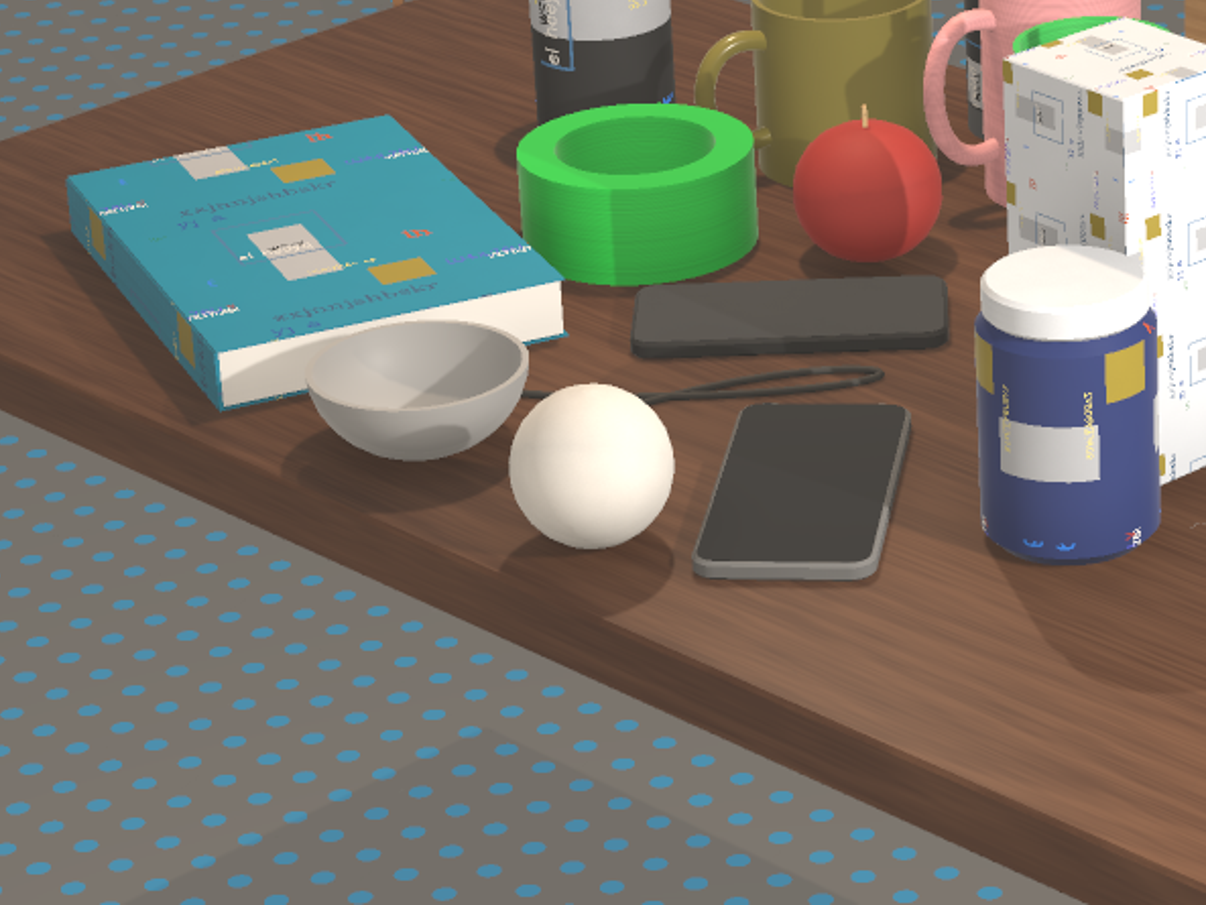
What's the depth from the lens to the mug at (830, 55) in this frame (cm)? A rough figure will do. 217
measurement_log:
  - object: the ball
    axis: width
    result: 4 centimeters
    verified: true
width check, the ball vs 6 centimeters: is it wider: no
